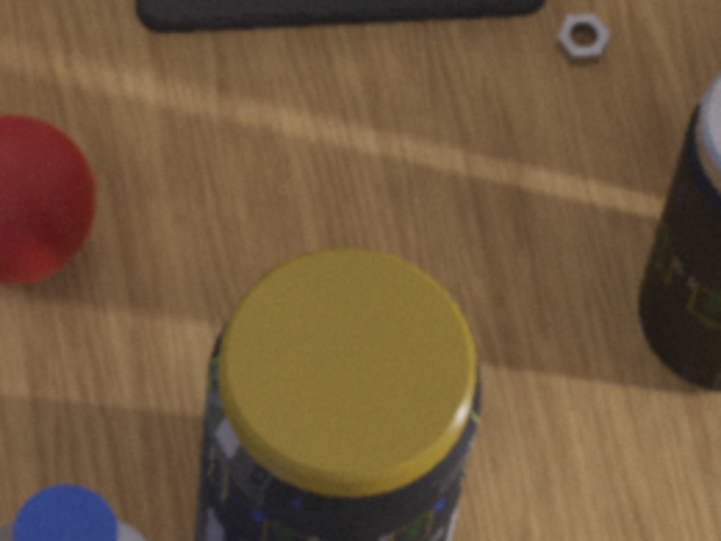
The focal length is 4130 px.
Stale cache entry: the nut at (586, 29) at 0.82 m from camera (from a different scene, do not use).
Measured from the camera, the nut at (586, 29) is 1.44 m away.
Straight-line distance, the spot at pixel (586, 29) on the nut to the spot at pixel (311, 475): 0.29 m.
